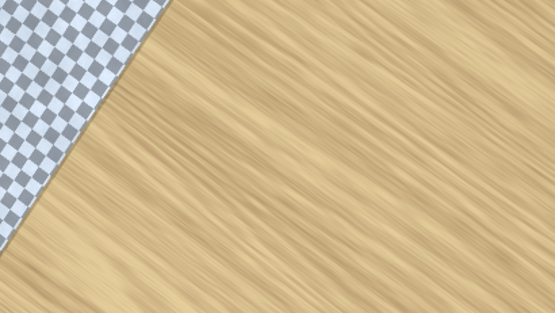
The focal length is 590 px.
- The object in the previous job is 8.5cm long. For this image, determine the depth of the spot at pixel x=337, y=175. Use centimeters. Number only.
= 18.7
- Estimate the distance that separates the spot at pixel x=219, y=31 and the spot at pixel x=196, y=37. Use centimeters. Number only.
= 0.8
